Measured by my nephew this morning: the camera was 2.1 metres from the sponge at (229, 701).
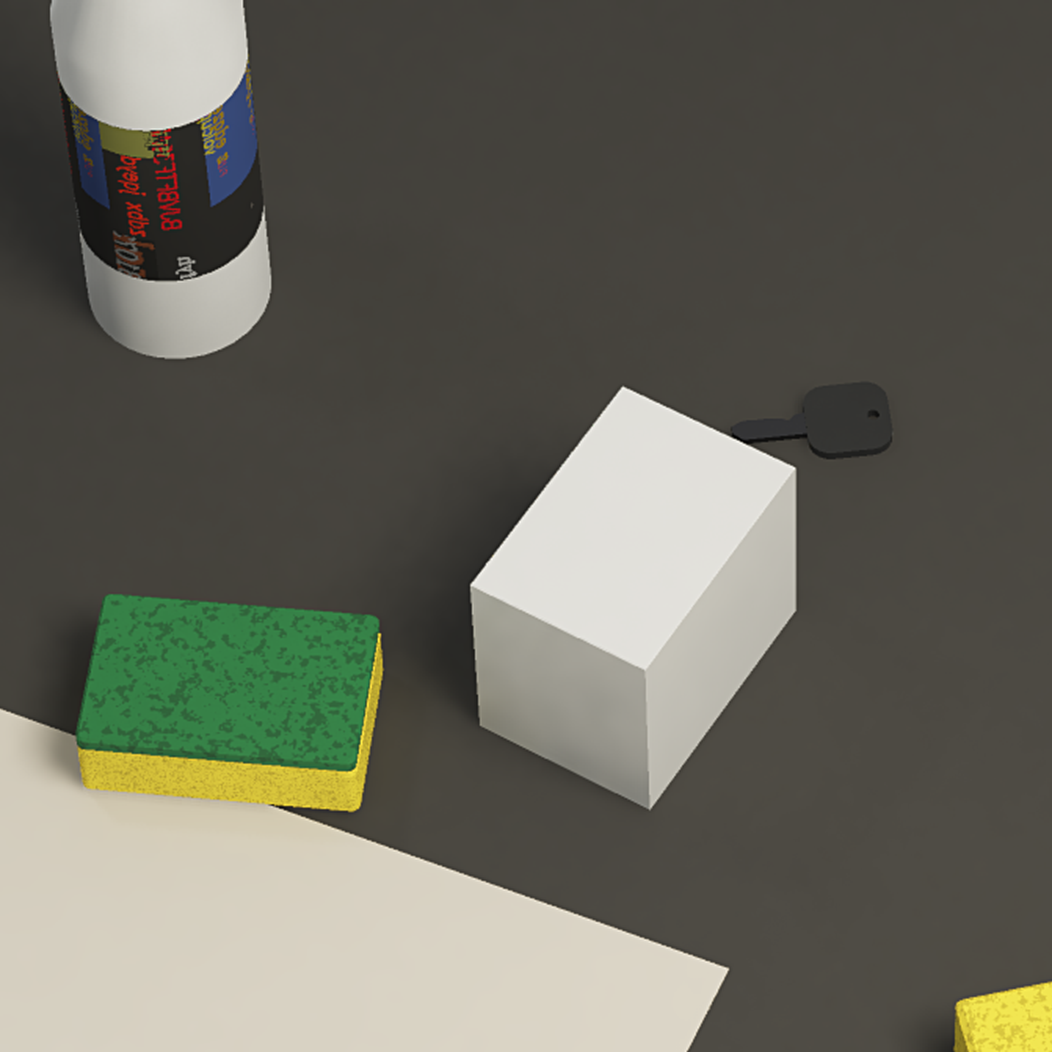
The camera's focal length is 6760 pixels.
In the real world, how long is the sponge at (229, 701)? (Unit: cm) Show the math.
Distance ≈ 210.0 cm (your figure)
Edges: (85, 689), (374, 714)
Apparent size = √((374 − 85)² + (714 − 689)²) = 290 px
Actual size = distance × apparent size ÷ focal length = 210.0 × 290 ÷ 6760 = 9.0 cm
